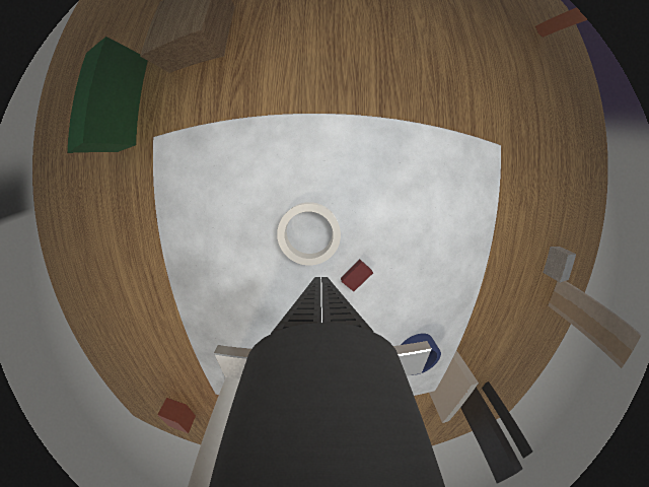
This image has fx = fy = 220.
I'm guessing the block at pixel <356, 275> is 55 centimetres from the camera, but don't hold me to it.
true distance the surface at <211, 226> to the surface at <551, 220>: 255 centimetres
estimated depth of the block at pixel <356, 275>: 36.1 centimetres
